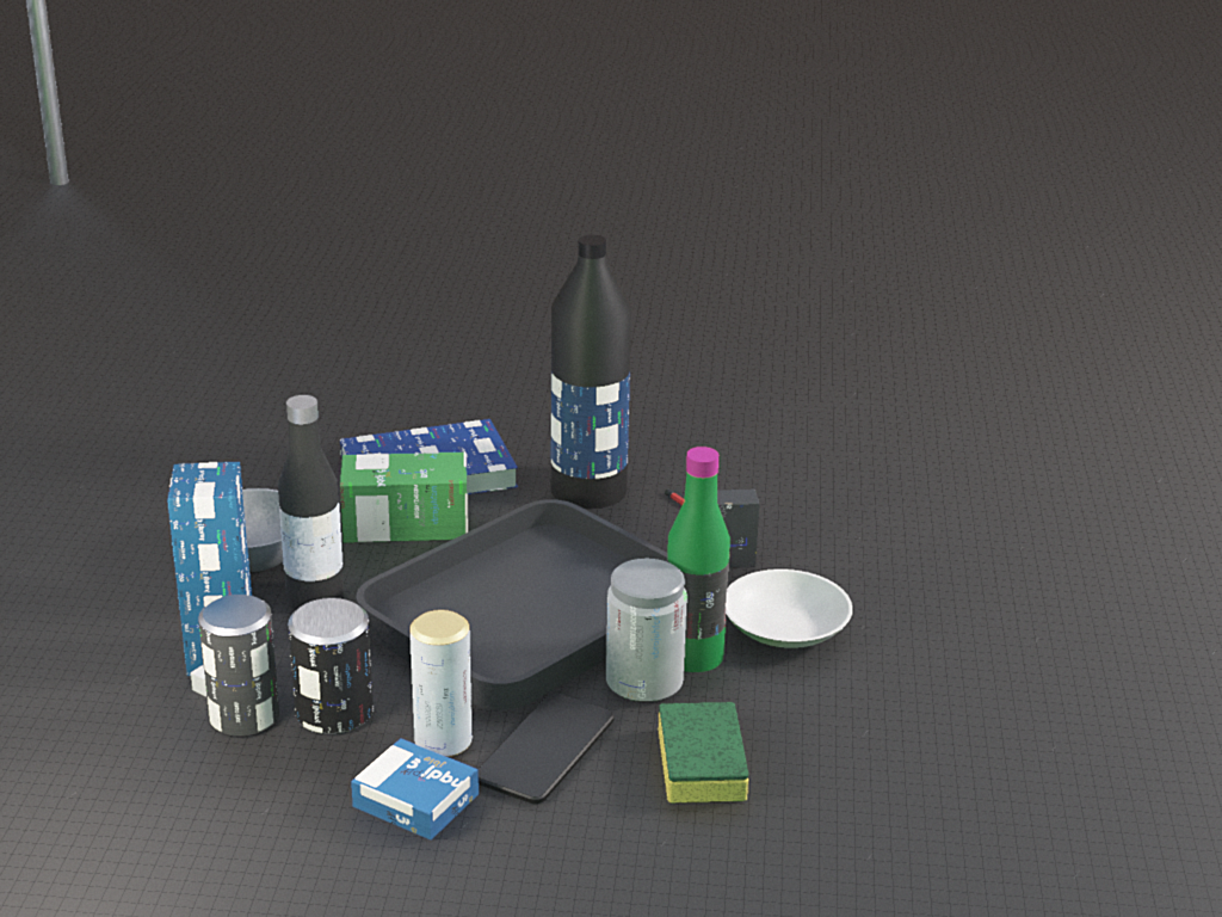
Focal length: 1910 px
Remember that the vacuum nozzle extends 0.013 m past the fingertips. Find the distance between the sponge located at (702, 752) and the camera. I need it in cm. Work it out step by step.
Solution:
True size ≈ 7.5 cm
Edges: (662, 753), (744, 751)
Size in pixels = √((744 − 662)² + (753 − 751)²) = 82 px
Depth = focal length × true size / size in pixels = 1910 × 7.5 / 82 = 174.7 cm
